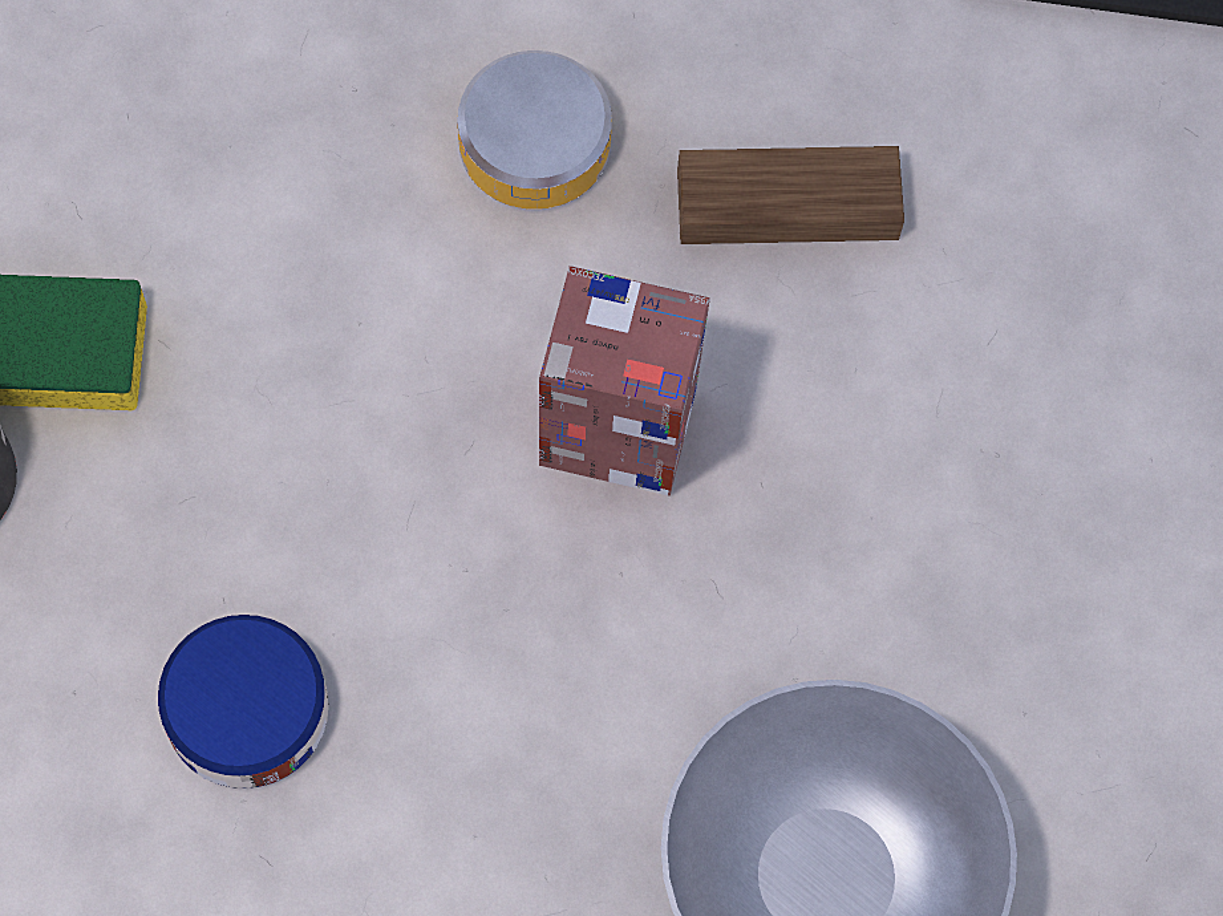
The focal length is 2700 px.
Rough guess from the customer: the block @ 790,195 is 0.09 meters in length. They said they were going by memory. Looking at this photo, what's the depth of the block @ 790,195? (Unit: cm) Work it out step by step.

Real size ≈ 12.2 cm
Edges: (679, 197), (902, 192)
Size in the image = √((902 − 679)² + (197 − 192)²) = 223 px
Depth = focal length × real size / size in the image = 2700 × 12.2 / 223 = 147.7 cm
